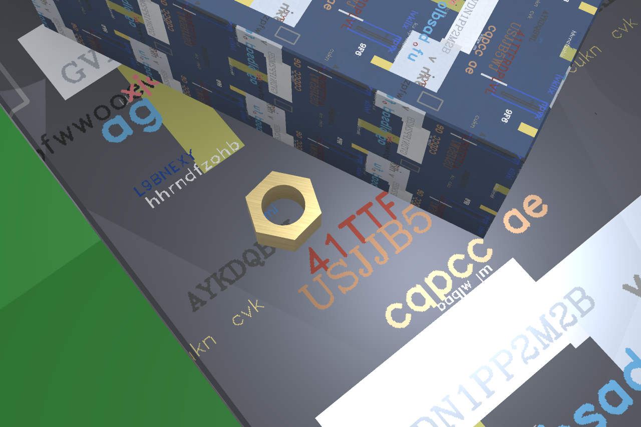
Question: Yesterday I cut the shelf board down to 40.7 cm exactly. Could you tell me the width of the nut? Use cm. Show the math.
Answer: Depth ≈ 32.3 cm
Edge pixels: (251, 221), (317, 201)
Size in pixels = √((317 - 251)² + (221 - 201)²) = 69 px
Focal length ≈ 860 px
Real size = depth · size in pixels / focal length = 32.3 · 69 / 860 = 2.6 cm
